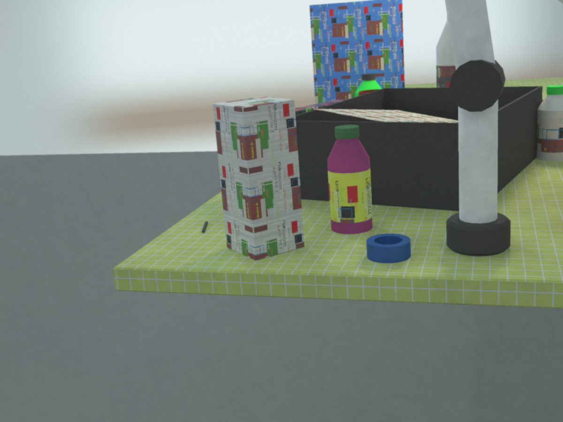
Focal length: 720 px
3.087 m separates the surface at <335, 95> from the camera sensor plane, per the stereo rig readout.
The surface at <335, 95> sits 3.087 m from the camera.
